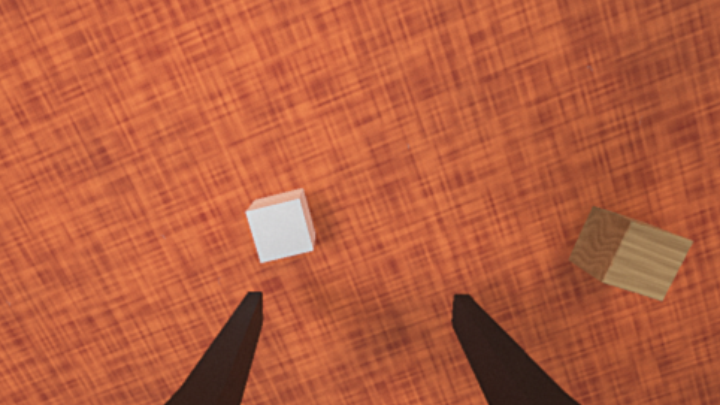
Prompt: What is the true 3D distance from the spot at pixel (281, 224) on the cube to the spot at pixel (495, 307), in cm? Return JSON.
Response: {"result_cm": 10.1}

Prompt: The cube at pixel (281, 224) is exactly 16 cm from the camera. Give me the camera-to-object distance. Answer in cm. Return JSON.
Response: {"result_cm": 16}

